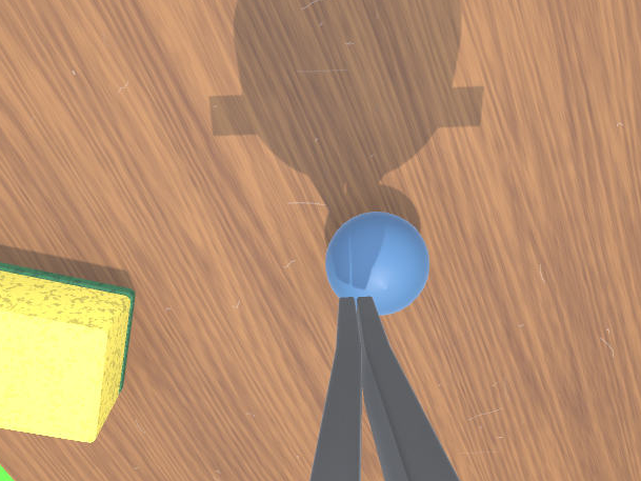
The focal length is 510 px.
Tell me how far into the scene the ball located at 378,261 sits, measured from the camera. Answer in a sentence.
The distance between the lens and the ball located at 378,261 is 190 mm.

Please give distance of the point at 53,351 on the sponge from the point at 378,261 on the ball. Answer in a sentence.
The point at 53,351 on the sponge and the point at 378,261 on the ball are 133 mm apart.

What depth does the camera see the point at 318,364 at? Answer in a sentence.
The camera sees the point at 318,364 at a depth of 254 mm.

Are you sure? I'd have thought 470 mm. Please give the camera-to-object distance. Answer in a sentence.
The point at 318,364 has a depth from the camera of 254 mm.

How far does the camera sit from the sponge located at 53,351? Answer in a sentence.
Seen from the camera, the sponge located at 53,351 lies at a depth of 202 mm.

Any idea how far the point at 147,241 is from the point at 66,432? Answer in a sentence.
Measured in 3D, the distance from the point at 147,241 to the point at 66,432 is 87 mm.

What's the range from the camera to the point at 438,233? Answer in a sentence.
The camera is separated from the point at 438,233 by 230 mm.

